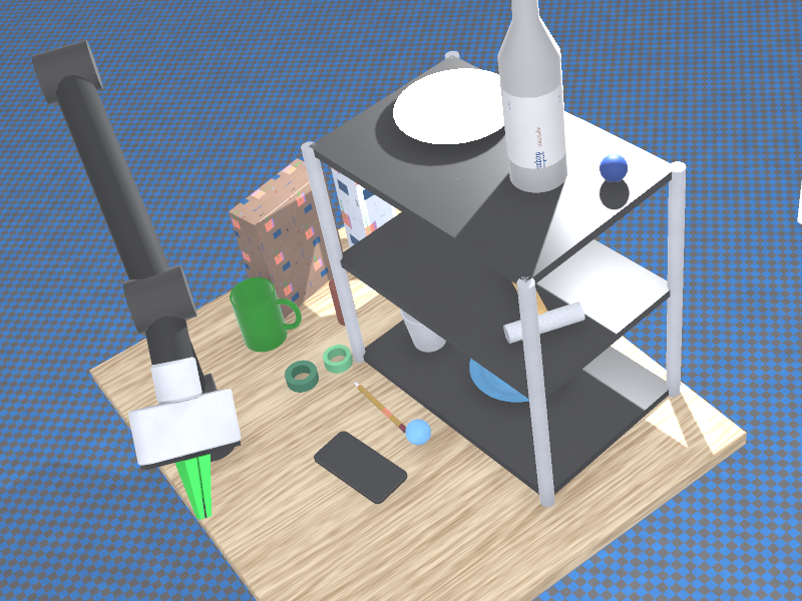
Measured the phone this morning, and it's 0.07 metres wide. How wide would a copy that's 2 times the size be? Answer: 0.14 metres.
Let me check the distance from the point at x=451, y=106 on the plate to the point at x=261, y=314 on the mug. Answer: About 0.53 metres.
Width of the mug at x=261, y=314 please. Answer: About 0.13 metres.
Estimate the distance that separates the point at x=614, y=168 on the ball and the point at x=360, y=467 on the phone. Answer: About 0.64 metres.
